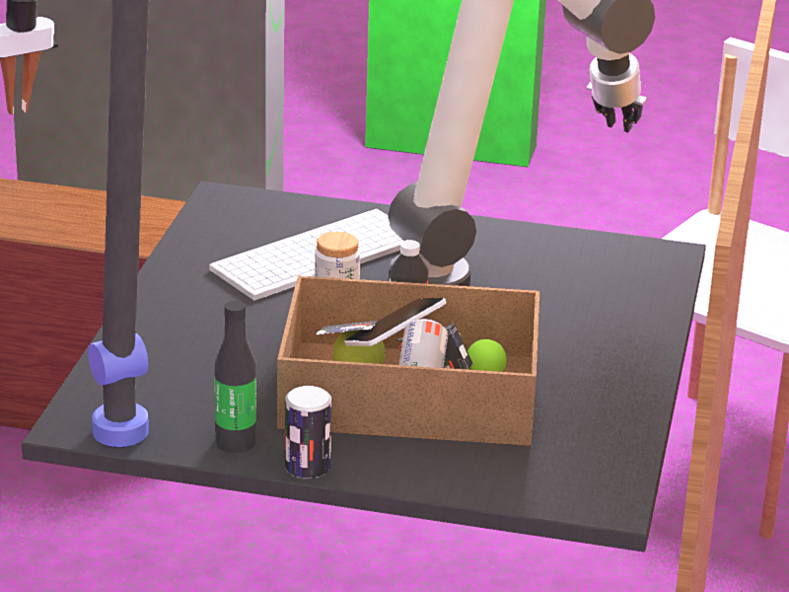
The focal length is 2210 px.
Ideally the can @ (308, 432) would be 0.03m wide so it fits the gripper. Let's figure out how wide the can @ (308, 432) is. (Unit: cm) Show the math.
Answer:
Distance ≈ 316.0 cm
Opposite edges: (285, 432), (330, 432)
Span in pixels = 330 - 285 = 45 px
Real span = distance · span in pixels / focal length = 316.0 · 45 / 2210 = 6.4 cm
